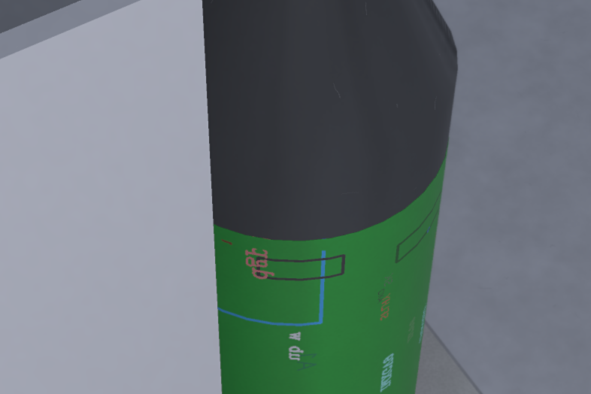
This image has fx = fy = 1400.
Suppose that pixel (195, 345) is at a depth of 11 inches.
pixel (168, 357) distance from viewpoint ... 10.9 inches.
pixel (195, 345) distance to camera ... 11 inches.
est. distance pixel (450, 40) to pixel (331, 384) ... 3.7 inches.
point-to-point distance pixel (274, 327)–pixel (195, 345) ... 2.1 inches.
